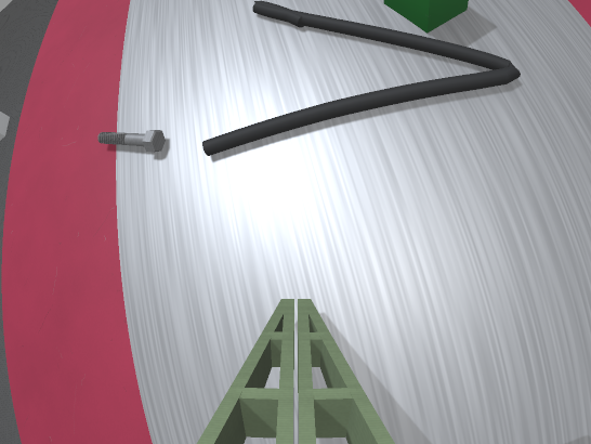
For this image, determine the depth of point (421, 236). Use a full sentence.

The camera sees point (421, 236) at a depth of 4.3in.

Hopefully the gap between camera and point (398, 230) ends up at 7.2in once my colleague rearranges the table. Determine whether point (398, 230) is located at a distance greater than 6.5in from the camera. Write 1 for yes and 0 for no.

0

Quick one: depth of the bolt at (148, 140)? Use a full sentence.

The range from the camera to the bolt at (148, 140) is 5.5in.

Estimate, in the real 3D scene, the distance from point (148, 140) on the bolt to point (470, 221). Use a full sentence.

Going straight from point (148, 140) on the bolt to point (470, 221) covers 5.1in.

